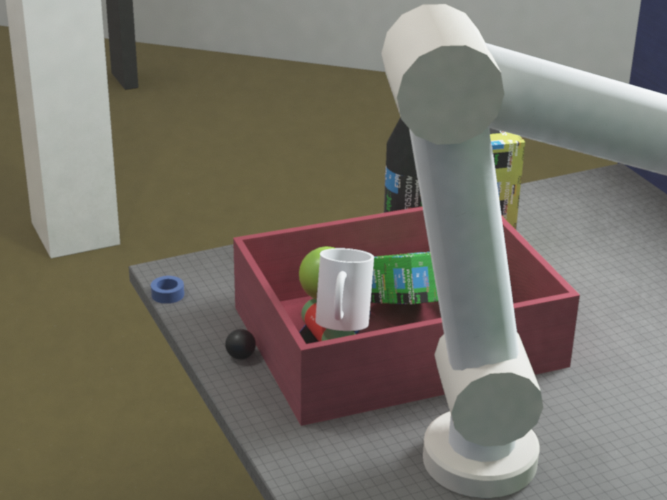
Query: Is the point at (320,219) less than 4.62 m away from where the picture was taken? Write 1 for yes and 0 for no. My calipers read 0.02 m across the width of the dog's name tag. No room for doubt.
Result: 1
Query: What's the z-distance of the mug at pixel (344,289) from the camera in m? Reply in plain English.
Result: About 1.7 m.
